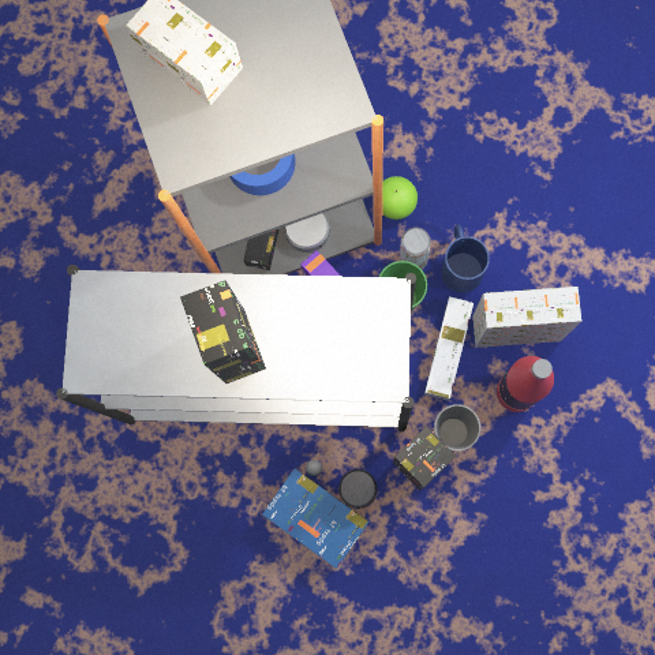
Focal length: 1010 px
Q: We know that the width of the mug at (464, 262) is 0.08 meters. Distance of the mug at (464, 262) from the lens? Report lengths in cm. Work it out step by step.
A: Actual size = 8.0 cm (from the question)
Edges: (445, 253), (486, 268)
Size in the image = sqrt((486 - 445)^2 + (268 - 253)^2) = 44 px
Depth = focal length * actual size / size in the image = 1010 * 8.0 / 44 = 183.6 cm
